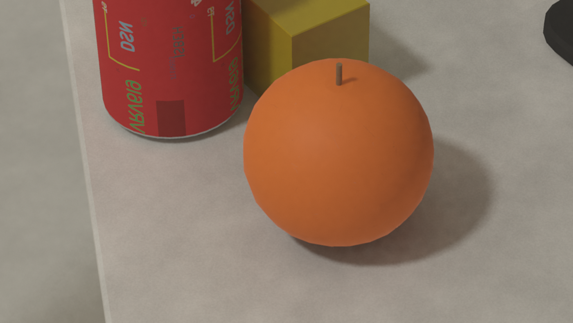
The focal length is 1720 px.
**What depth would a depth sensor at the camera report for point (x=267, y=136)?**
69.8 centimeters

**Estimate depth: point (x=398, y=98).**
70.2 centimeters

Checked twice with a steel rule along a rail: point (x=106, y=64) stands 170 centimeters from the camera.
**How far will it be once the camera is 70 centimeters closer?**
100 centimeters

